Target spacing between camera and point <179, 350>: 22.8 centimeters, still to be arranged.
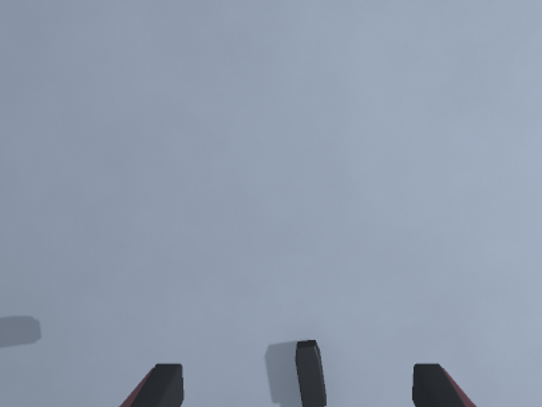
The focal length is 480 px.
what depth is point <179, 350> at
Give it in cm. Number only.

25

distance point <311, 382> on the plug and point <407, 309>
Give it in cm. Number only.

6

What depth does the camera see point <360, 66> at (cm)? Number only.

22

